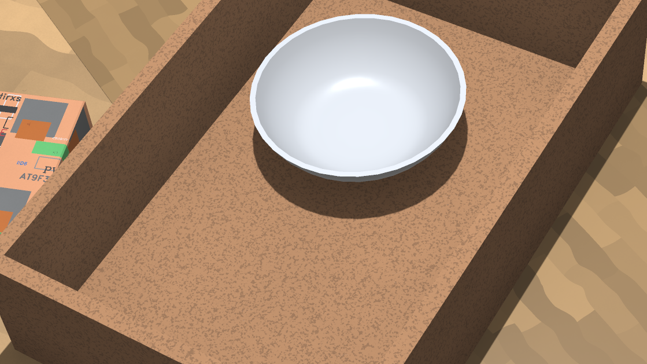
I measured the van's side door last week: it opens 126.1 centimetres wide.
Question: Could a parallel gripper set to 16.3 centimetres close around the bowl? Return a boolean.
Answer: True

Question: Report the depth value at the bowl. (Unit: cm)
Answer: 86.2

